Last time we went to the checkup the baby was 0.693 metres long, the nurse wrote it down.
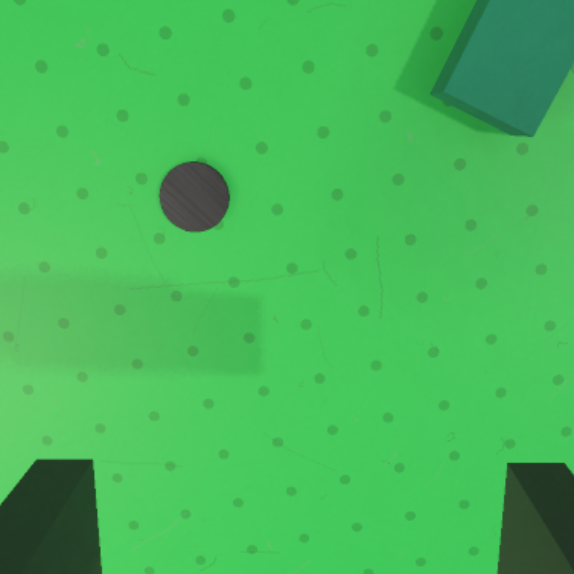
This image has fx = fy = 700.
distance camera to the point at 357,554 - 0.21 metres
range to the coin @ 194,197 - 0.184 metres
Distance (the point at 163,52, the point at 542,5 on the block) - 0.09 metres
